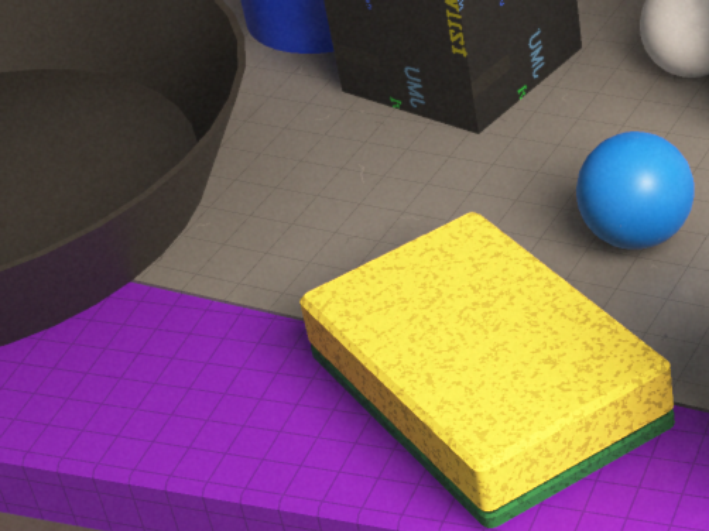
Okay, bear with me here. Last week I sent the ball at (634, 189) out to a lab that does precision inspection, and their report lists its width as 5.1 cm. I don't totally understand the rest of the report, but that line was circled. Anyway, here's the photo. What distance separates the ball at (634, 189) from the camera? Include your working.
Actual size = 5.1 cm (from the question)
Endpoints: (593, 232), (677, 148)
Size in the image = sqrt((677 - 593)^2 + (232 - 148)^2) = 119 px
Focal length: about 1850 px
Distance = focal length * actual size / size in the image = 1850 * 5.1 / 119 = 79.3 cm
